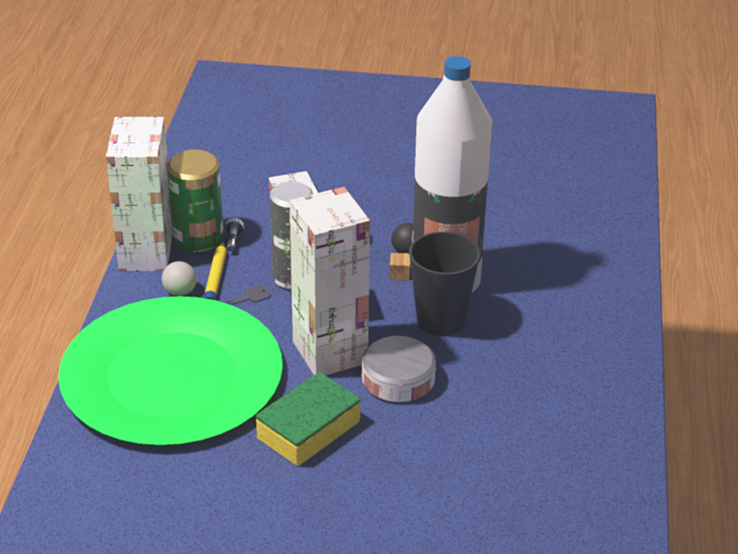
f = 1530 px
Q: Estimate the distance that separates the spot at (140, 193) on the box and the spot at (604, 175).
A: Approx. 2.2 feet.
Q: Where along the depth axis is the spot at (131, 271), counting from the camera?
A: Approx. 6.4 feet.
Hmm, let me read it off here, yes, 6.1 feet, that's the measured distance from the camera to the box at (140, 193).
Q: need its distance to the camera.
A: 6.1 feet.
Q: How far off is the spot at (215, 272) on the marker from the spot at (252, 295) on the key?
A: Approx. 0.2 feet.
